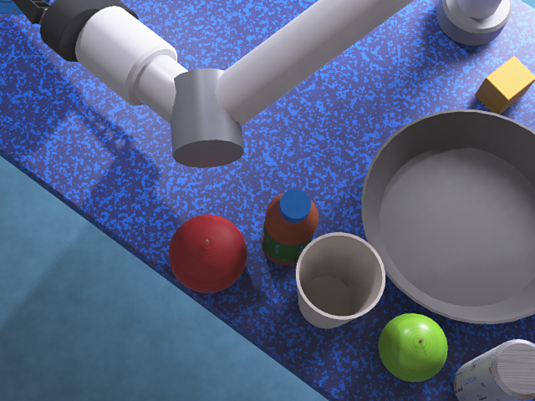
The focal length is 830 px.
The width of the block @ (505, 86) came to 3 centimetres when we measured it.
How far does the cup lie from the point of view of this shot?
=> 64 centimetres.
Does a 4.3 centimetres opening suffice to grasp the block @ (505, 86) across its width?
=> Yes.
